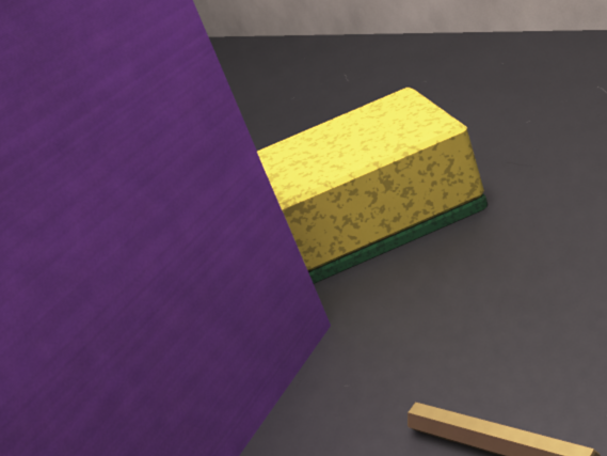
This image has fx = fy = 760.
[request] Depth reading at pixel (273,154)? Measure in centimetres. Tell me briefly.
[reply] Depth: 35.4 centimetres.
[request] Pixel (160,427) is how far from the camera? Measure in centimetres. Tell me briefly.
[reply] About 21.9 centimetres from the camera.
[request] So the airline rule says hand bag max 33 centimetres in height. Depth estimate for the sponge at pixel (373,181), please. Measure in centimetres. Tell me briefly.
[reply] Its depth is about 30.7 centimetres.
